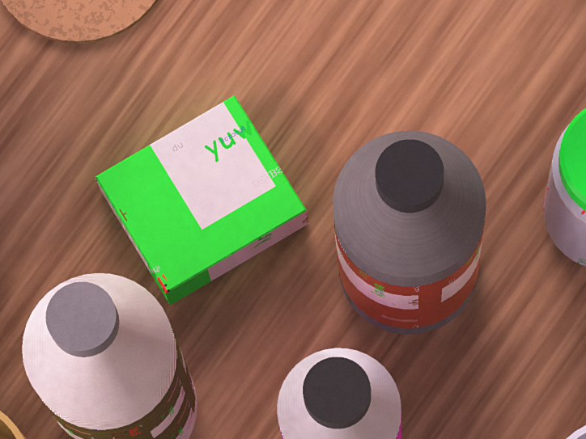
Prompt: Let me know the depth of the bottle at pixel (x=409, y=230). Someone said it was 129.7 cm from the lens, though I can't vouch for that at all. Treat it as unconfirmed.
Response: approx. 114.7 cm

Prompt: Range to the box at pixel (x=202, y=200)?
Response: approx. 127.7 cm

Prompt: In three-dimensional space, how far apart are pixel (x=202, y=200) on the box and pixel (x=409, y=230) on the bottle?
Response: approx. 16.2 cm

